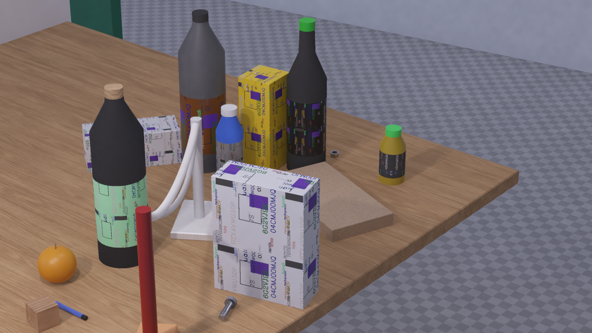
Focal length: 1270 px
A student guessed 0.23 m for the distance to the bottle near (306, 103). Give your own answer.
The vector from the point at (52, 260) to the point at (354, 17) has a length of 3.55 m.
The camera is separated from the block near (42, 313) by 1.94 m.
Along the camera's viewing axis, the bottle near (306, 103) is 2.36 m out.
